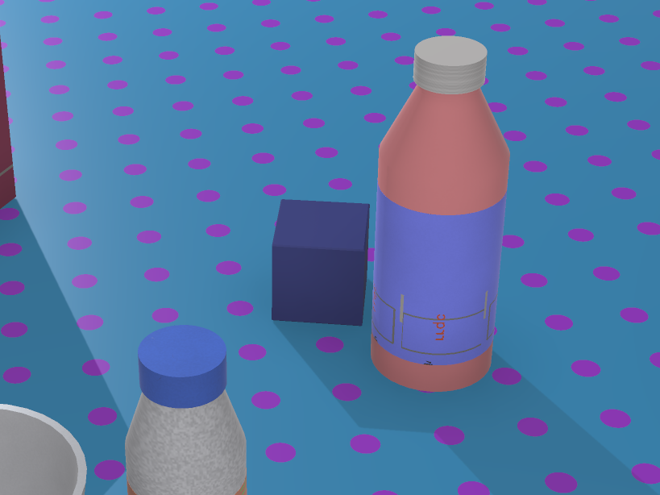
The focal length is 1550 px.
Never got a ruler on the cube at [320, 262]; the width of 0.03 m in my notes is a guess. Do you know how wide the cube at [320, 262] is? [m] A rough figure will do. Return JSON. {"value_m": 0.05}
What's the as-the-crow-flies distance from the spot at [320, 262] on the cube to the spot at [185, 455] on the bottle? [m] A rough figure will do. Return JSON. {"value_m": 0.23}
